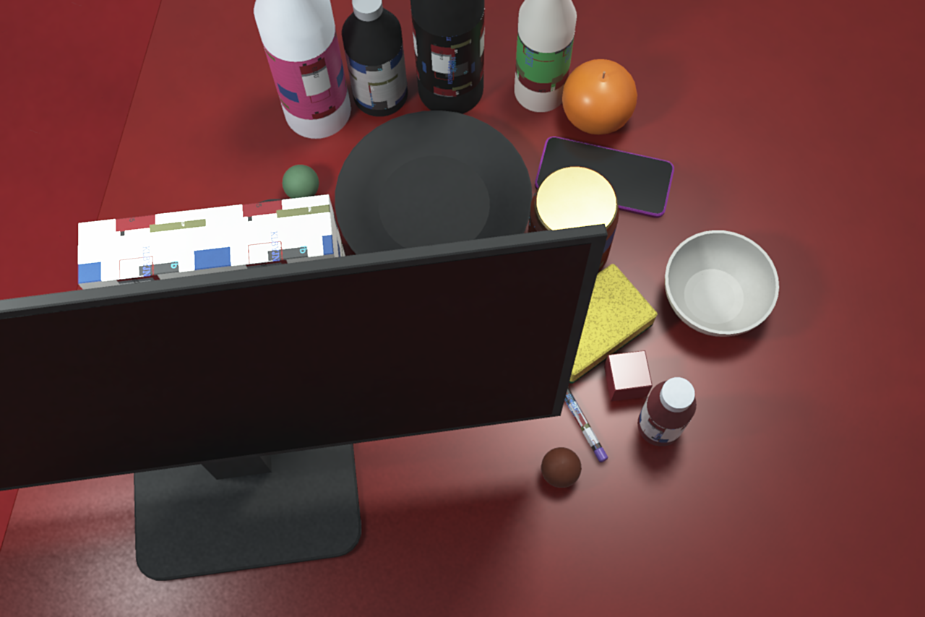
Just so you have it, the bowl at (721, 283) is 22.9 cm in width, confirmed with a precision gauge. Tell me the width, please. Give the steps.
Actual span = 22.9 cm (given)
Answer: 22.9 cm
